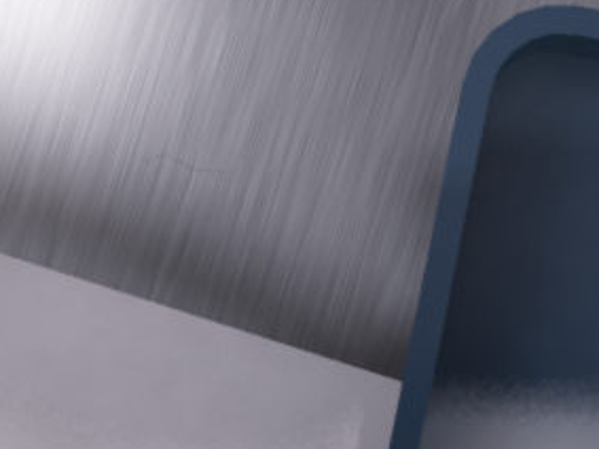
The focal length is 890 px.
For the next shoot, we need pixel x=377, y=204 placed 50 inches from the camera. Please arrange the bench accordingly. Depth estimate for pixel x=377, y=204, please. 9.1 inches
